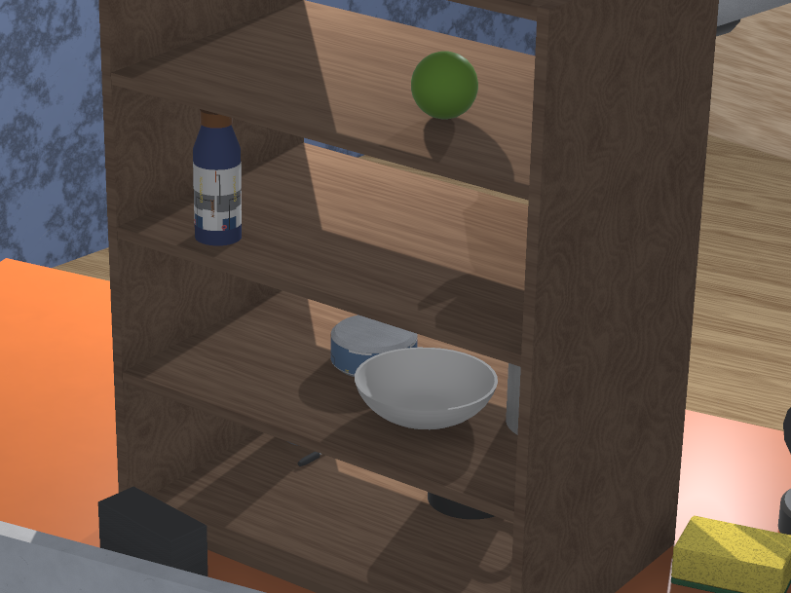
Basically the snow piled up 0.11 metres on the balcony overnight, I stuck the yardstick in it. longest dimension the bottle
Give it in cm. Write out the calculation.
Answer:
Distance from the camera ≈ 215.7 cm
Edges: (217, 114), (217, 244)
Apparent size = 244 - 114 = 130 px
Focal length ≈ 2350 px
Actual size = distance from the camera · apparent size / focal length = 215.7 · 130 / 2350 = 11.9 cm
